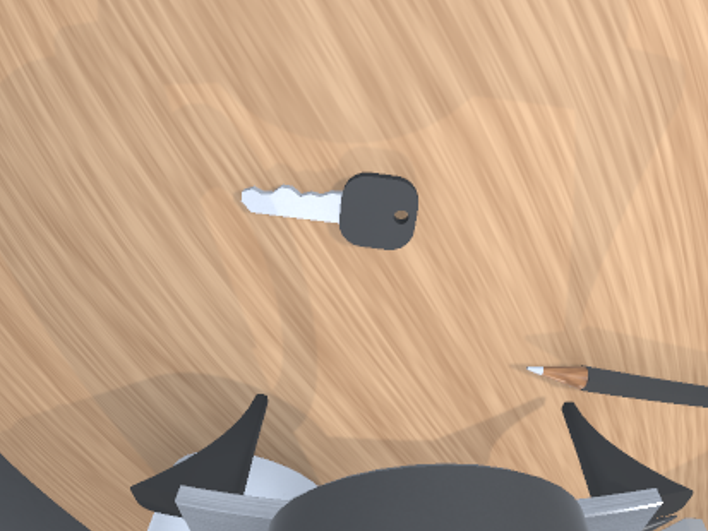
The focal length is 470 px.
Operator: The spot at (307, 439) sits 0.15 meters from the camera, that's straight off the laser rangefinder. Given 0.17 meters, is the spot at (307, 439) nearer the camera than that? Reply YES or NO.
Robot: YES
